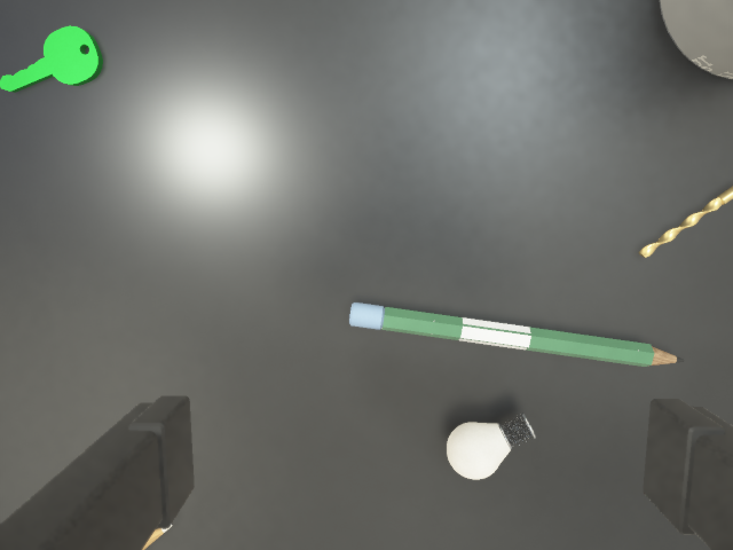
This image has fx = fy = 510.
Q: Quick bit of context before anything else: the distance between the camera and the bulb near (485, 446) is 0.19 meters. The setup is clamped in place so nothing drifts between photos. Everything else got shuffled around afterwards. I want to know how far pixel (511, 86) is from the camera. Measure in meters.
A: The z-distance from the camera to pixel (511, 86) is 0.186 meters.
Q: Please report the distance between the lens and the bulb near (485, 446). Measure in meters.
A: The camera sees the bulb near (485, 446) at a depth of 0.19 meters.
